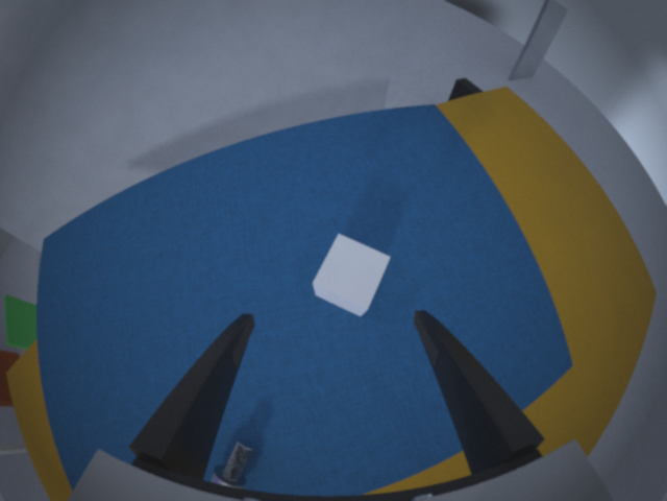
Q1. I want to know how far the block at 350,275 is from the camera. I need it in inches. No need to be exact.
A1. 7 inches

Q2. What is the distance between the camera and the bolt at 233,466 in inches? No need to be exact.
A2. 6 inches

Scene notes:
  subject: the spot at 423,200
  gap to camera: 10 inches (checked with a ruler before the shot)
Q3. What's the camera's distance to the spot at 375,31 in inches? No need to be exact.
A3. 19 inches

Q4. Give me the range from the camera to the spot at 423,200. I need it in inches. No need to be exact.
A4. 10 inches

